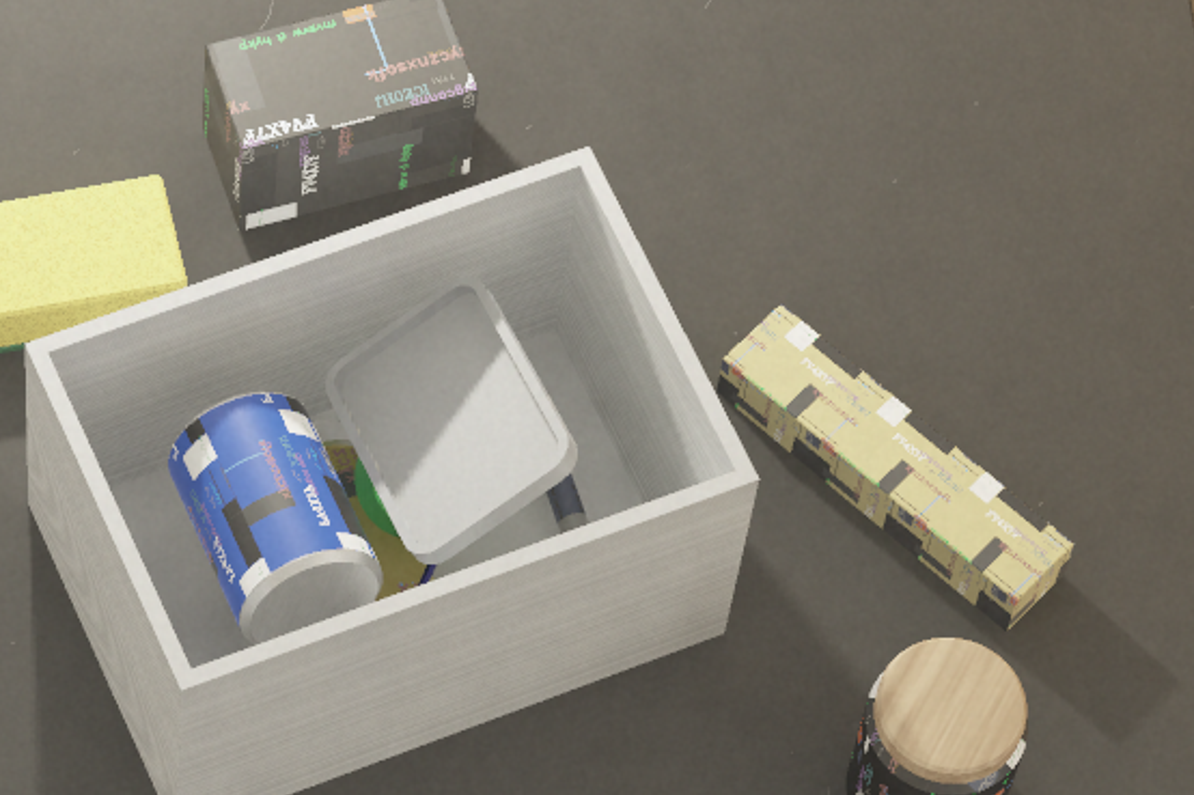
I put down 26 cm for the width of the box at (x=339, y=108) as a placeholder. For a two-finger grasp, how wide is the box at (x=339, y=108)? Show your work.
Depth ≈ 293.2 cm
Edge pixels: (208, 141), (471, 74)
Span in the image = √((471 - 208)² + (141 - 74)²) = 271 px
Focal length ≈ 5660 px
True span = depth · span in the image / focal length = 293.2 · 271 / 5660 = 14.0 cm
